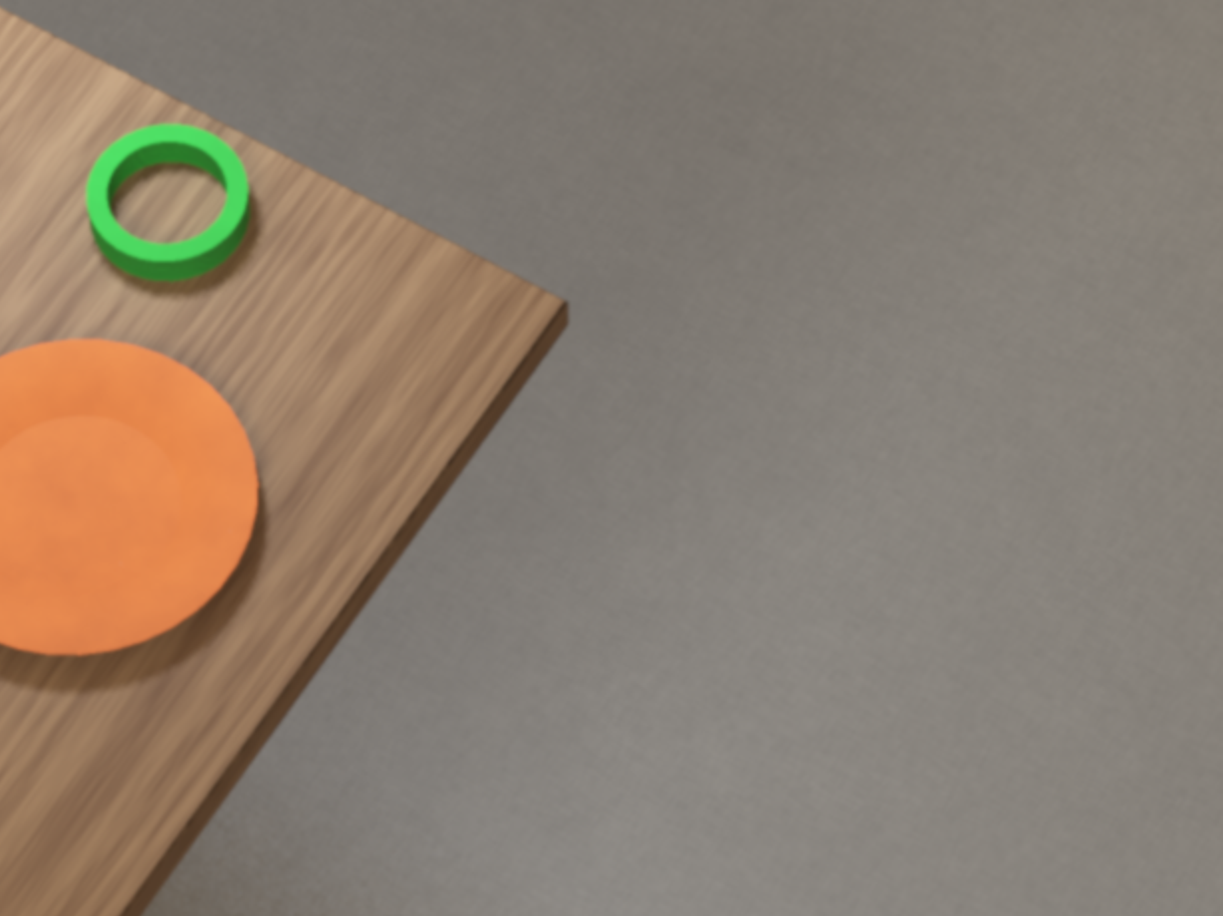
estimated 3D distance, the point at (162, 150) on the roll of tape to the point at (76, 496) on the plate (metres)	0.25
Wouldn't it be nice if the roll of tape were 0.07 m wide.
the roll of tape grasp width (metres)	0.1
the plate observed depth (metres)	4.33
